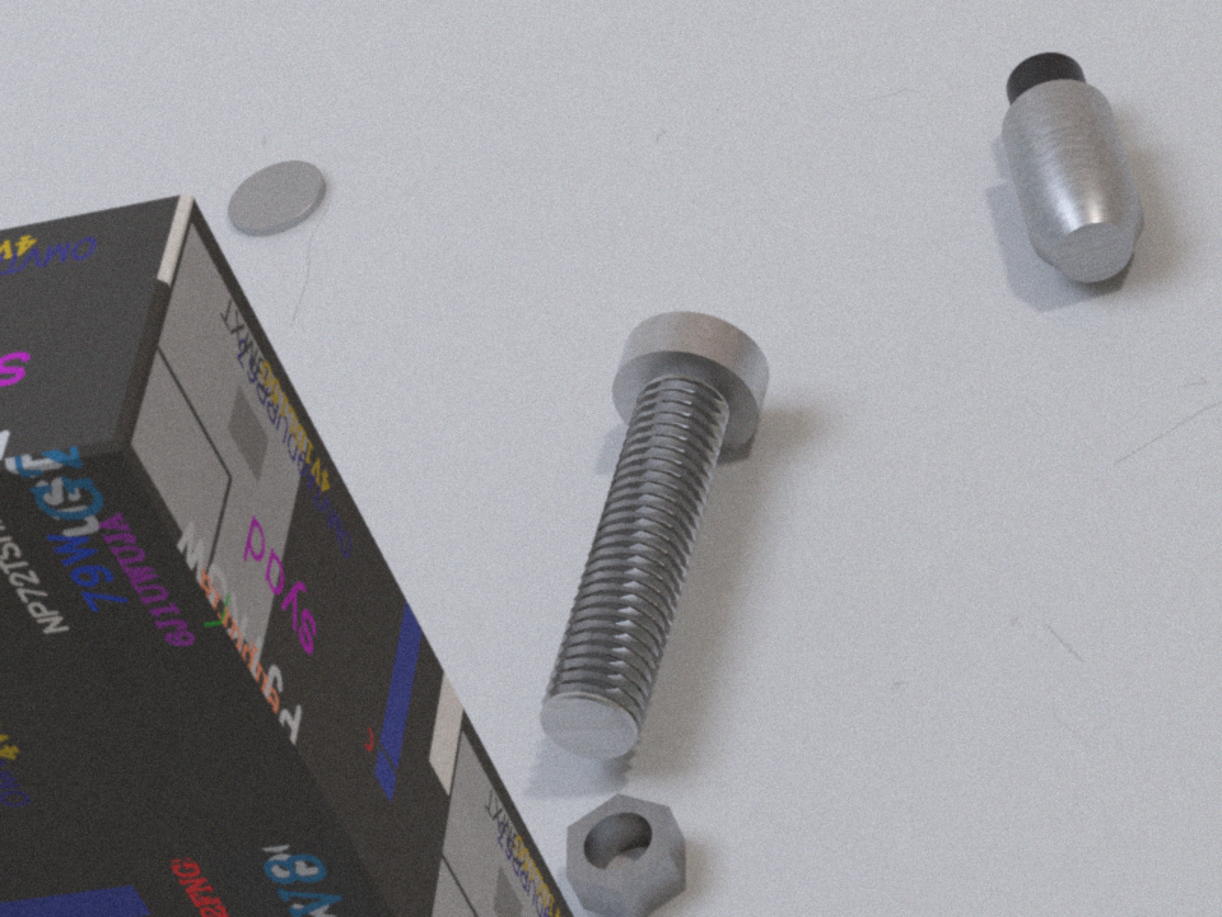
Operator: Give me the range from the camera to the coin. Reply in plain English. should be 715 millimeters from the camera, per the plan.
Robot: The z-distance from the camera to the coin is 654 millimeters.
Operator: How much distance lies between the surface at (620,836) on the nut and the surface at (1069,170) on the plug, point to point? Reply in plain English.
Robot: Going straight from the surface at (620,836) on the nut to the surface at (1069,170) on the plug covers 137 millimeters.
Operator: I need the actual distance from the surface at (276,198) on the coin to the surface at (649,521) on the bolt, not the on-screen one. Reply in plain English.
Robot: As the crow flies, the surface at (276,198) on the coin to the surface at (649,521) on the bolt is 154 millimeters.
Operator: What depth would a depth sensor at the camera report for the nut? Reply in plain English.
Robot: The camera is separated from the nut by 509 millimeters.
